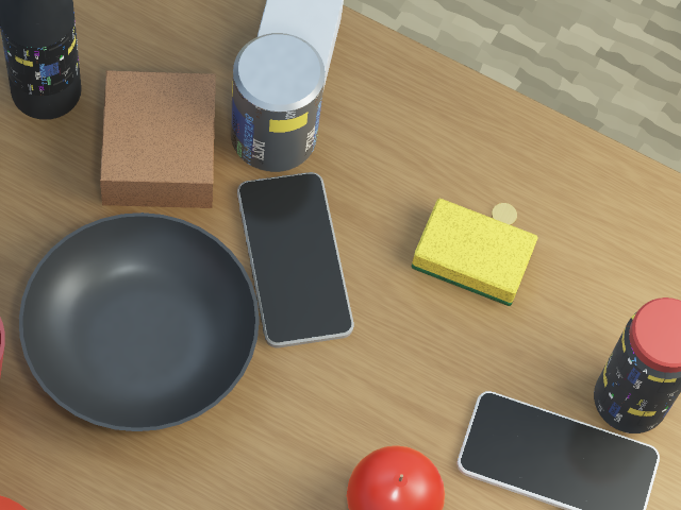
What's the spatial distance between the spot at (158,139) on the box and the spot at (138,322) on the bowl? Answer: Around 15 centimeters.
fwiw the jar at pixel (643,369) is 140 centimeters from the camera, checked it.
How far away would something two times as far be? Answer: That comes to 280 centimeters.
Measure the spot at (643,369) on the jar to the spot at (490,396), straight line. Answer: Straight line: 15 centimeters.
